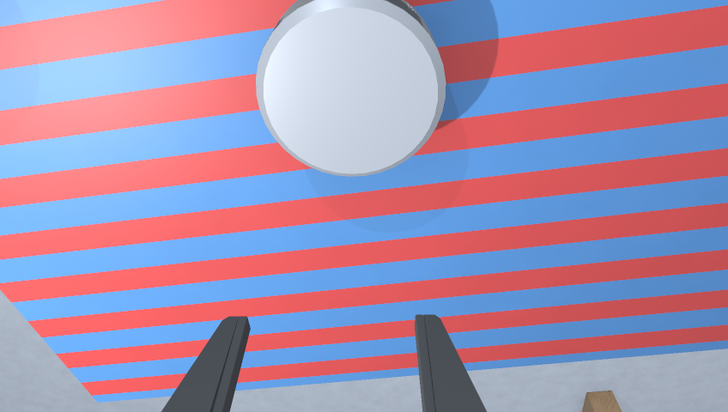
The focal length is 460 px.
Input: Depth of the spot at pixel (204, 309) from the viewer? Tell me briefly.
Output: Close to 333 millimeters.
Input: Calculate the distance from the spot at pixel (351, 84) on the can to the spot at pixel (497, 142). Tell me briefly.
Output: 99 millimeters or so.
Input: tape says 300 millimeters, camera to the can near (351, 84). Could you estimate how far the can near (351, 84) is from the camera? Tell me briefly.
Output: Depth: 300 millimeters.
